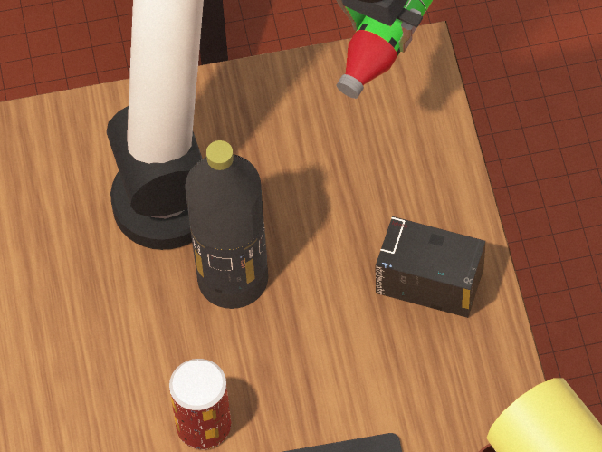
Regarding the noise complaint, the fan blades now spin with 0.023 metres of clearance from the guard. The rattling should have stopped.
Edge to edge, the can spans 0.06 metres.
